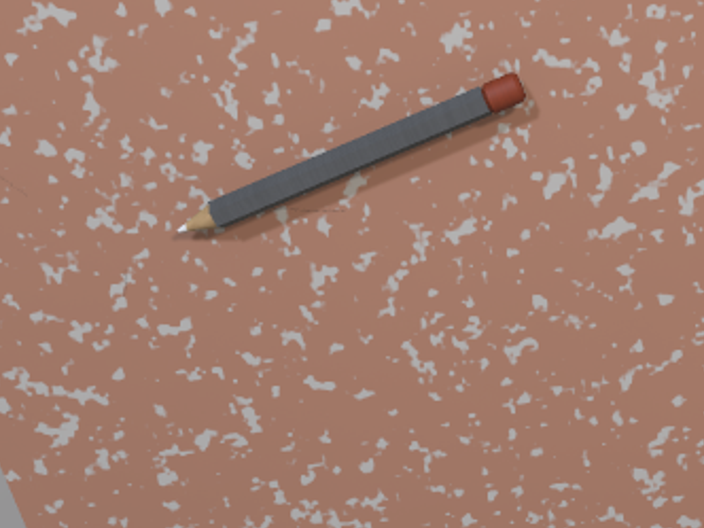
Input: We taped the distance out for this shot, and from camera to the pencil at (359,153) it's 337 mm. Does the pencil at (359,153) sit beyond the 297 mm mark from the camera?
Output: Yes.
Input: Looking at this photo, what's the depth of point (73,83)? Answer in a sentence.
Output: It's 347 mm away.
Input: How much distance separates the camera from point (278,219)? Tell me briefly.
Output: 357 mm.
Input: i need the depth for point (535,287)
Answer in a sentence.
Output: It's 358 mm away.
